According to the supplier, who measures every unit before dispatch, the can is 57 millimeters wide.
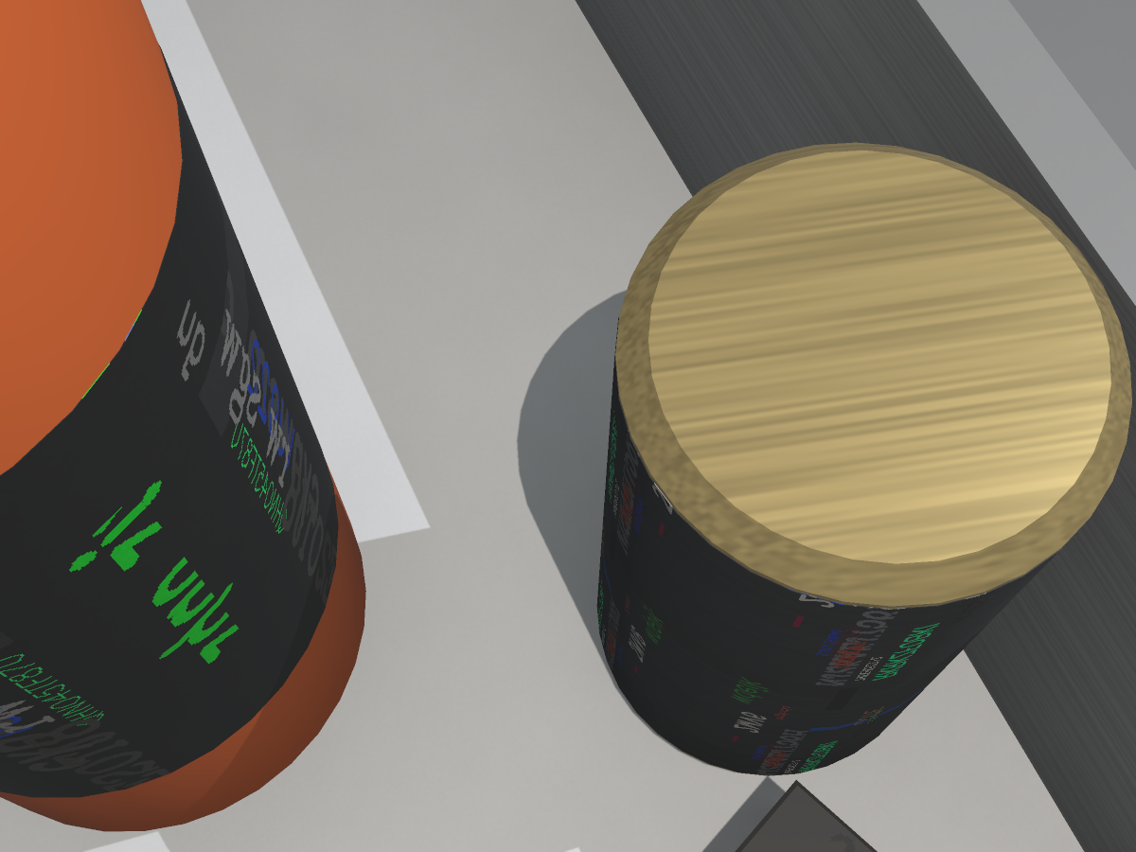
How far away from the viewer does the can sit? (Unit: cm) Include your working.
Physical span = 5.7 cm, as given
Edges: (638, 265), (995, 615)
Span in the image = √((995 - 638)² + (615 - 265)²) = 500 px
Focal length ≈ 1450 px
Distance from the camera = focal length × physical span / span in the image = 1450 × 5.7 / 500 = 16.5 cm
